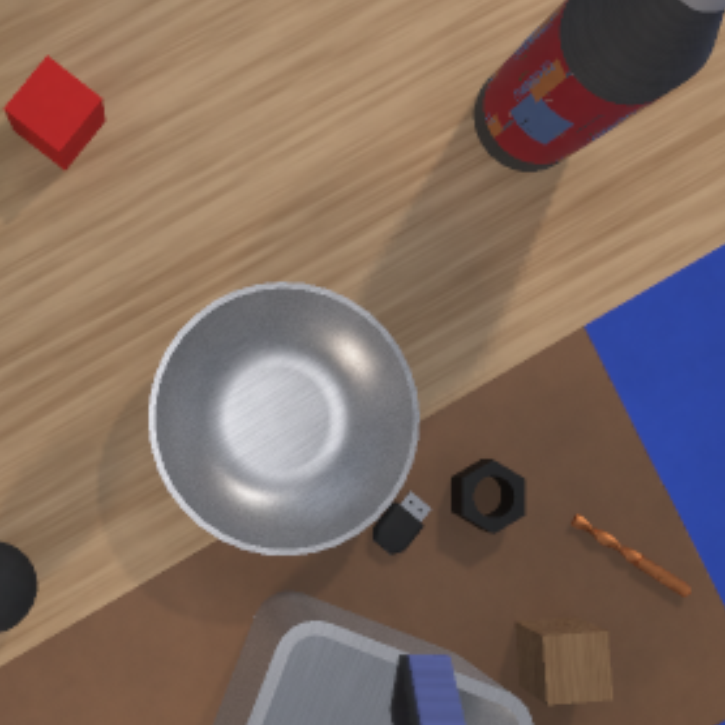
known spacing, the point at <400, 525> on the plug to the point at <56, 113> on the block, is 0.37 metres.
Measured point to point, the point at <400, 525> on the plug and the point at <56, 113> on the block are 0.37 metres apart.
